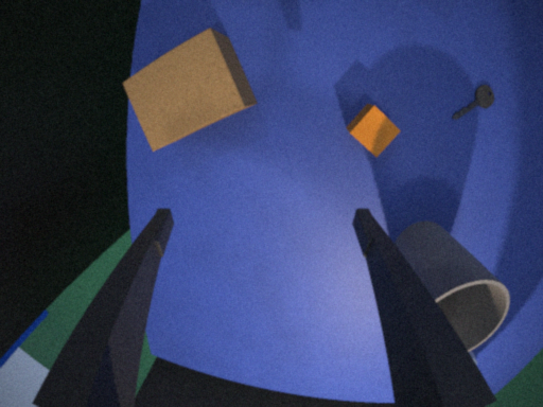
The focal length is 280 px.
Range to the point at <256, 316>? Roughly 332 mm.
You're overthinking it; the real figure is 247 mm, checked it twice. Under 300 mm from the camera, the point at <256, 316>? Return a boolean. True
